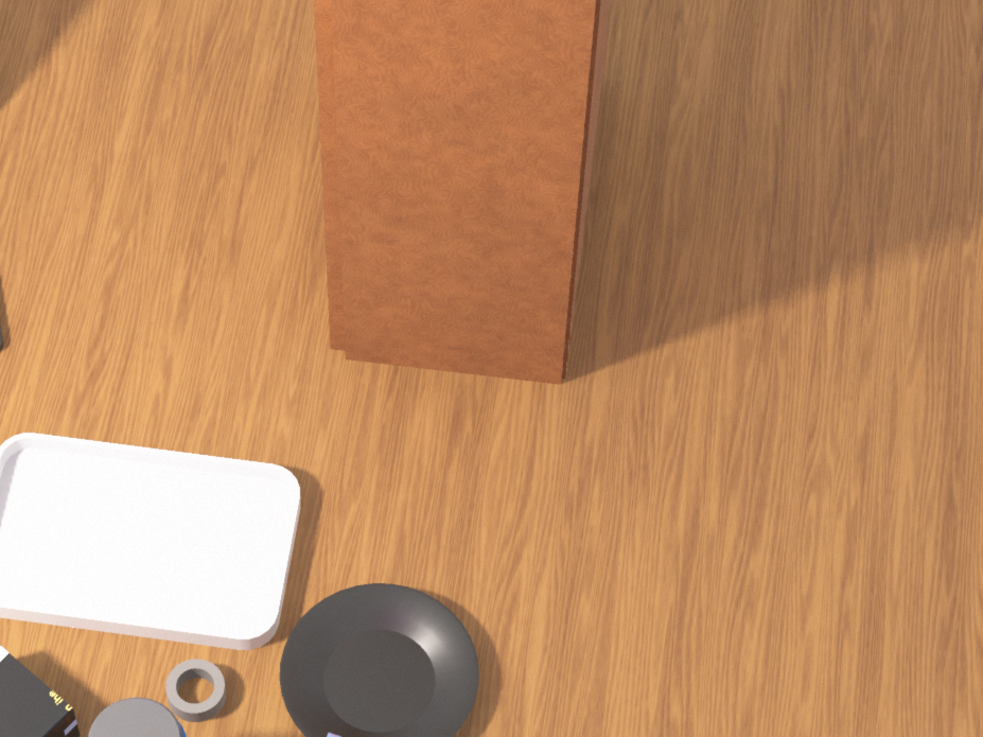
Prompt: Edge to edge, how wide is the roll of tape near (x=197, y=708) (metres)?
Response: approximately 0.05 metres

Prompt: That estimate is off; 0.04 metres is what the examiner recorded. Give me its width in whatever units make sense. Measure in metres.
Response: 0.04 metres

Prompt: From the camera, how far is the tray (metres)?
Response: approximately 2.02 metres

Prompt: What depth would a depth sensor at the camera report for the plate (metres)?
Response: approximately 1.96 metres

